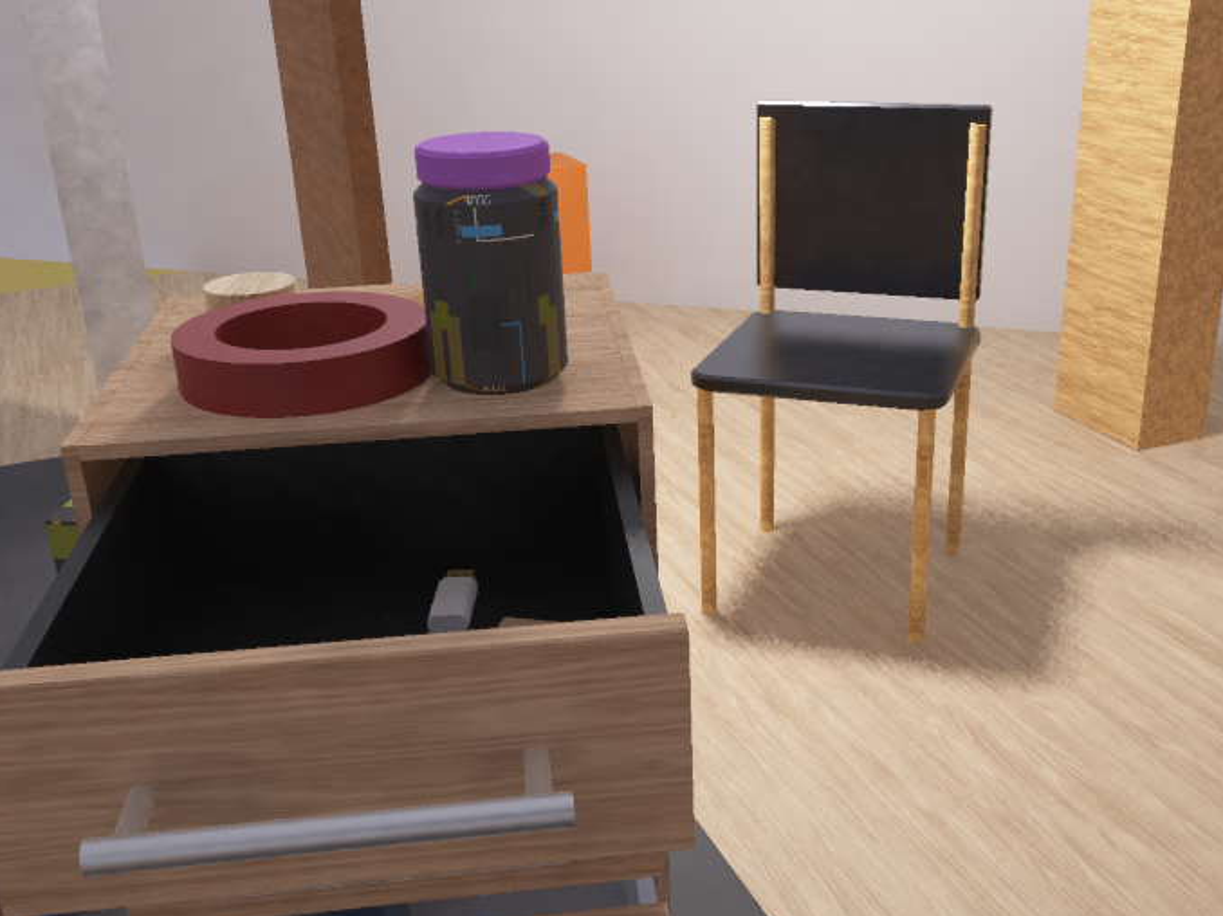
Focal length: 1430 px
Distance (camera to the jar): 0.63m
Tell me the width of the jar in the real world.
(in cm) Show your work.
Distance = 63.0 cm, as given
Endpoints: (420, 270), (560, 256)
Span in pixels = √((560 - 420)² + (270 - 256)²) = 141 px
Physical span = distance × span in pixels / focal length = 63.0 × 141 / 1430 = 6.2 cm
